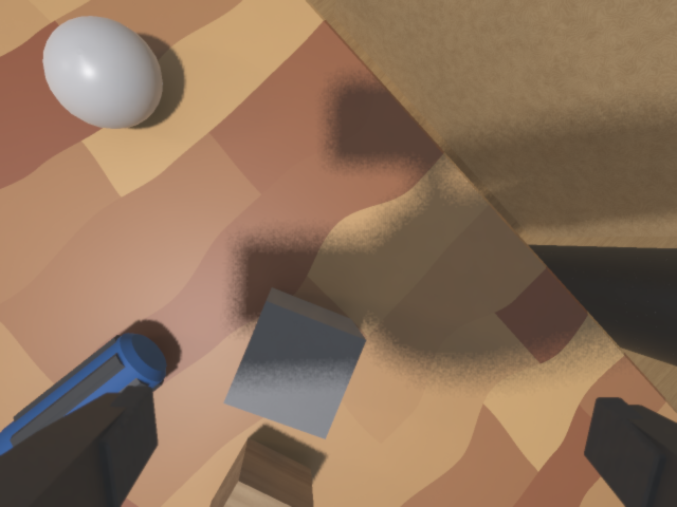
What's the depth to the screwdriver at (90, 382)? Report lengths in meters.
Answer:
0.153 metres.
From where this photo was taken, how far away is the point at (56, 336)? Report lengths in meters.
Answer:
0.176 metres.
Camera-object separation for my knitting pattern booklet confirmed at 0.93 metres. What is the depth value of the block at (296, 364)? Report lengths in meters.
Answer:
0.148 metres.
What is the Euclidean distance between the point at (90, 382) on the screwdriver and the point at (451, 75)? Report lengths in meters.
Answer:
0.76 metres.
